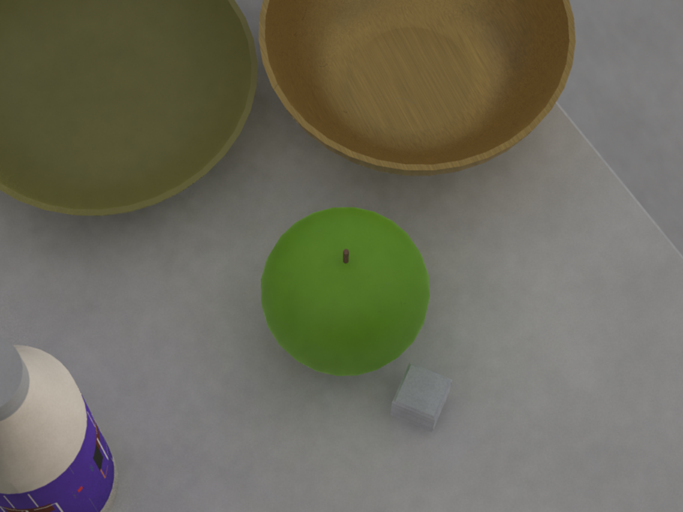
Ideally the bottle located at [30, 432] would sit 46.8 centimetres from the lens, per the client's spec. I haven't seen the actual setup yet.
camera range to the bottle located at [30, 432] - 54.1 centimetres
